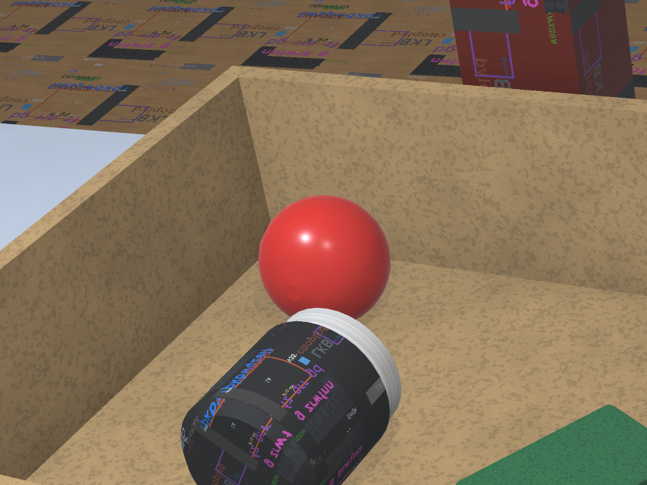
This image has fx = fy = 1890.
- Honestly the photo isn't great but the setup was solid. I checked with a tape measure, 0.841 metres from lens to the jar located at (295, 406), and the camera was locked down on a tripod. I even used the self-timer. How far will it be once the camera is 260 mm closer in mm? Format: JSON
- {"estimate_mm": 581}
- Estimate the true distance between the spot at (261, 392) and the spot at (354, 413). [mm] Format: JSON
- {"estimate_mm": 47}
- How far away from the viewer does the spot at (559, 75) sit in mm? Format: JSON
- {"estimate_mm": 979}
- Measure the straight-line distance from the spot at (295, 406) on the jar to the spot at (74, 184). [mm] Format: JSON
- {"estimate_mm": 441}
